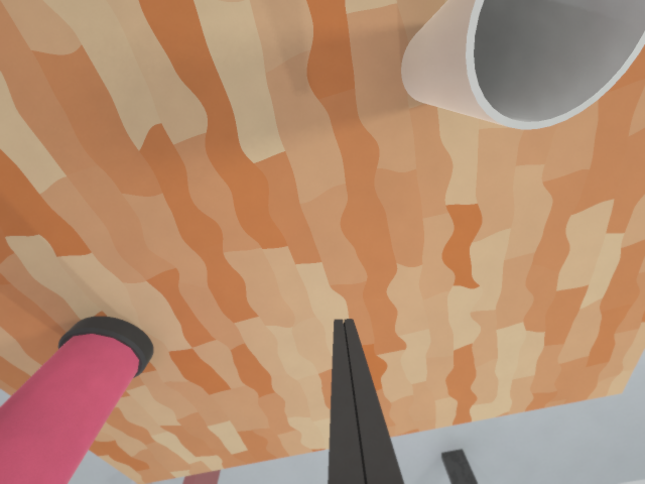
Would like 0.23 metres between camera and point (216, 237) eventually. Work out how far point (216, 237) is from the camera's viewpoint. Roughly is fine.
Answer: Along the camera's viewing axis, point (216, 237) is 0.25 metres out.
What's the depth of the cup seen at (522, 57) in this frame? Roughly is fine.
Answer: The cup seen at (522, 57) has a depth from the camera of 0.14 metres.
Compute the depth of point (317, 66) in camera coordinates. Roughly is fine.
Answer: Point (317, 66) has a depth from the camera of 0.19 metres.
